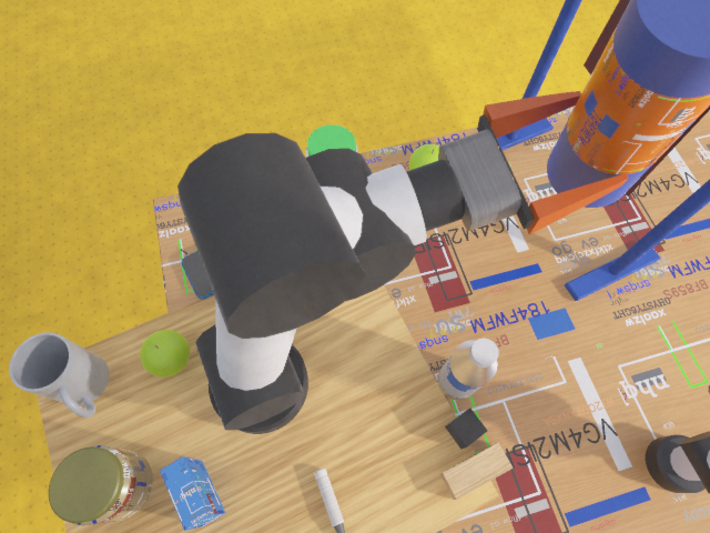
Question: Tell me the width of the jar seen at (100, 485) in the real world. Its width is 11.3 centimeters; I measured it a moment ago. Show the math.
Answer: Physical size ≈ 11.3 cm, as given
Answer: 11.3 cm
